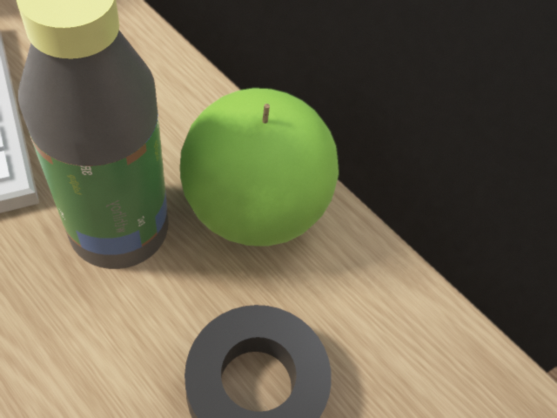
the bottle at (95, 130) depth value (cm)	23
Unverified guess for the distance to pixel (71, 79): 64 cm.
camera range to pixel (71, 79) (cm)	21
